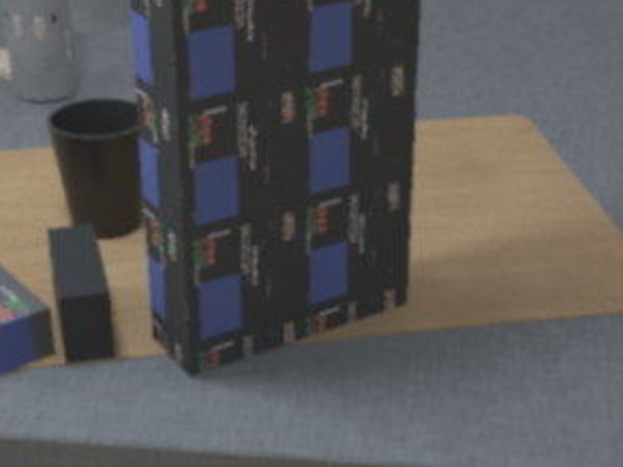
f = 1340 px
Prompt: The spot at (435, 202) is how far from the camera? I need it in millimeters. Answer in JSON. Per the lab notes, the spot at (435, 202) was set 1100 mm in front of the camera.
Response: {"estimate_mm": 1100}

